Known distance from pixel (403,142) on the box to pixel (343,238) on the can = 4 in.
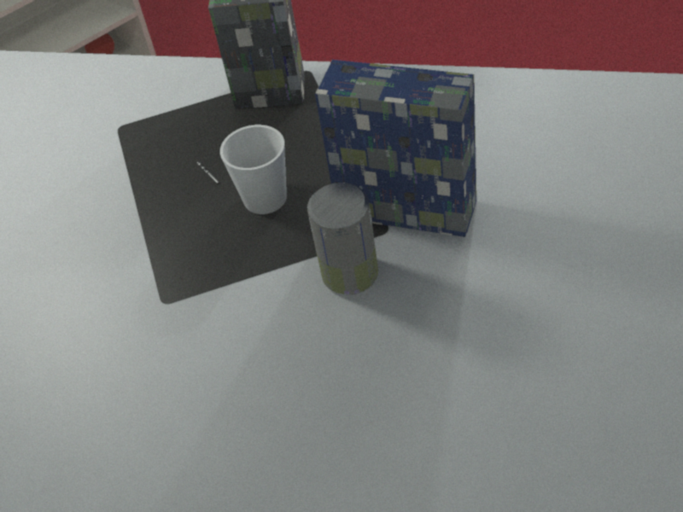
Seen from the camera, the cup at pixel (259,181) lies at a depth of 37 in.
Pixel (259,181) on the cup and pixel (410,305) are 7 in apart.
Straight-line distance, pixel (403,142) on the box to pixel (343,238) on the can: 4 in.
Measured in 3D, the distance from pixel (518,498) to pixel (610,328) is 7 in.
